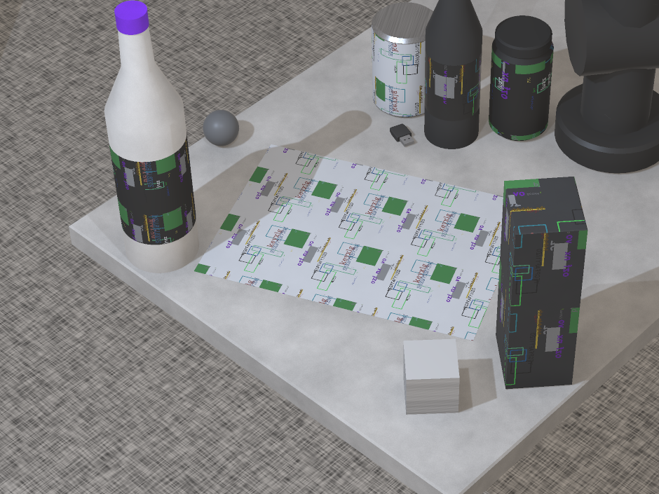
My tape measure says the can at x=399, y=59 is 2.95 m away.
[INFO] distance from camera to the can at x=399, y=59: 2.95 m.
